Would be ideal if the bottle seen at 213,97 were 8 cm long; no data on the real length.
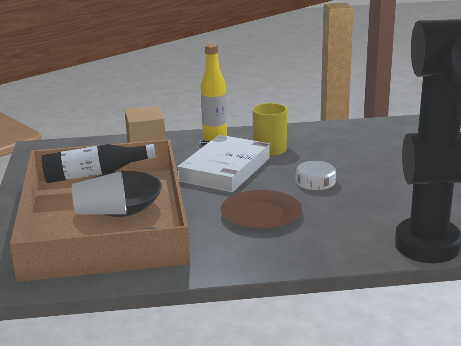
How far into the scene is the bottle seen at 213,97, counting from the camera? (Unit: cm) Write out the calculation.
Physical size ~ 22.6 cm
Edge pixels: (211, 44), (214, 137)
Apparent size = sqrt((214 - 211)**2 + (137 - 44)**2) = 93 px
Focal length ~ 750 px
Depth = focal length * physical size / apparent size = 750 * 22.6 / 93 = 182.3 cm
